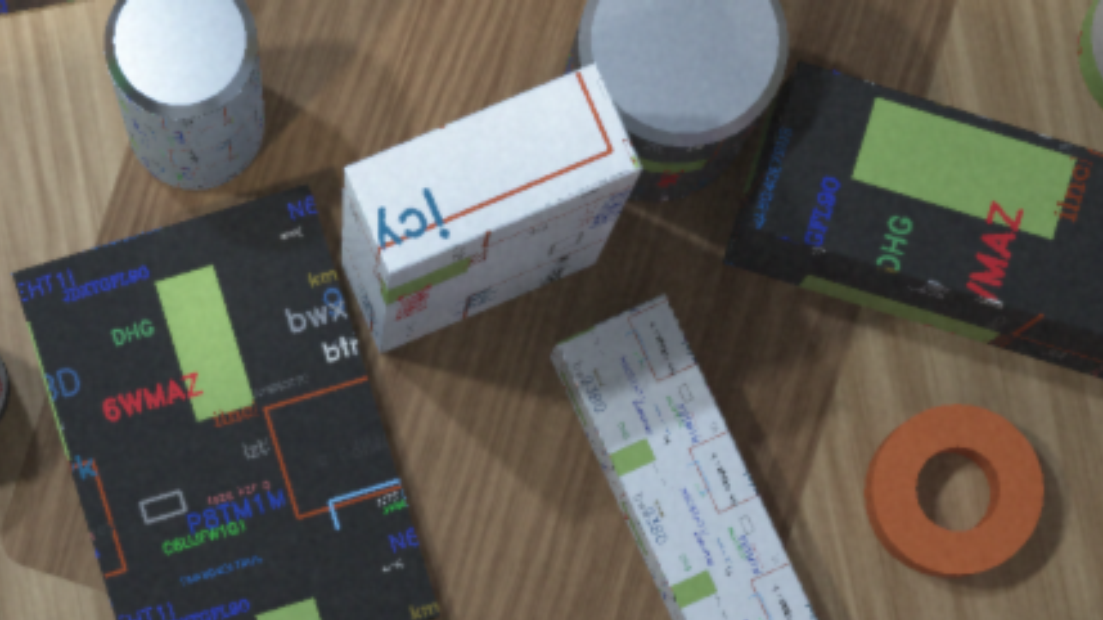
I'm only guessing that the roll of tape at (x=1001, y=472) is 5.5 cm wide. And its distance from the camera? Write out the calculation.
Real span ~ 6.7 cm
Opposite edges: (874, 531), (1032, 451)
Span in the image = sqrt((1032 - 874)**2 + (531 - 451)**2) = 177 px
Focal length ~ 3160 px
Depth = focal length * real span / span in the image = 3160 * 6.7 / 177 = 119.6 cm
